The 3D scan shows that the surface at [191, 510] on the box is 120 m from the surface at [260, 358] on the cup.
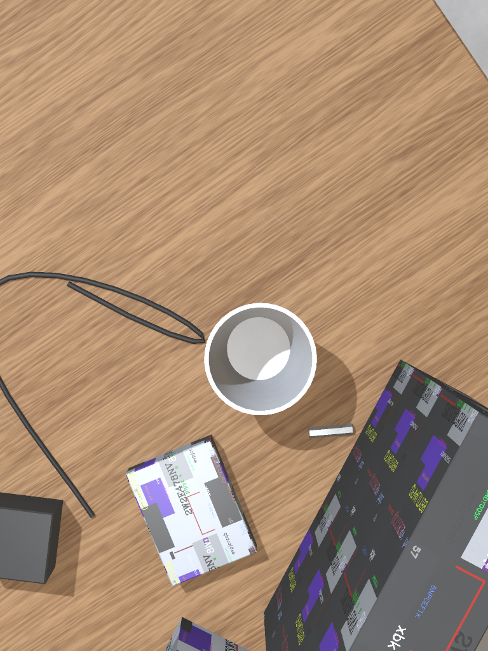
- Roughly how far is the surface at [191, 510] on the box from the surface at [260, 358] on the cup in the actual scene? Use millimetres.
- It looks closer to 124 mm, so I'd double-check that 120 m.
